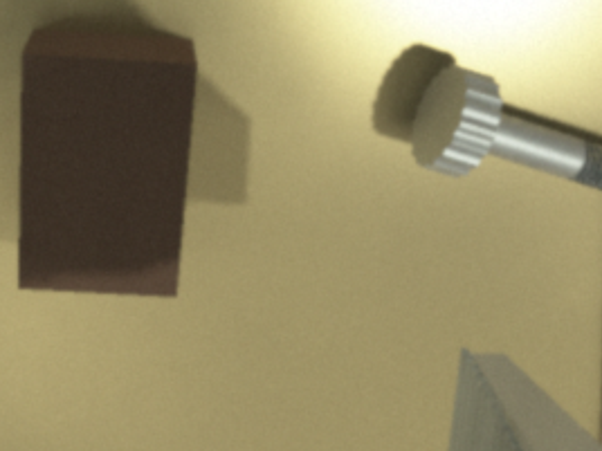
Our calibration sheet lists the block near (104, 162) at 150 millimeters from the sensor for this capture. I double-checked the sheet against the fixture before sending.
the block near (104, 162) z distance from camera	150 millimeters.
